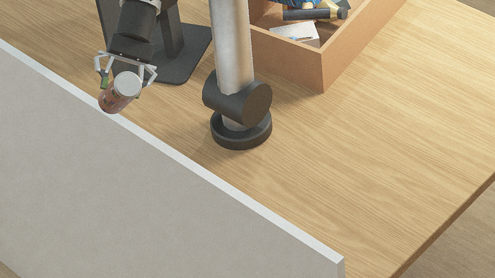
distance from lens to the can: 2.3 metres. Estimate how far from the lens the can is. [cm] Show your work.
Depth ≈ 230.0 cm (from the question)
So the depth is 230.0 cm.
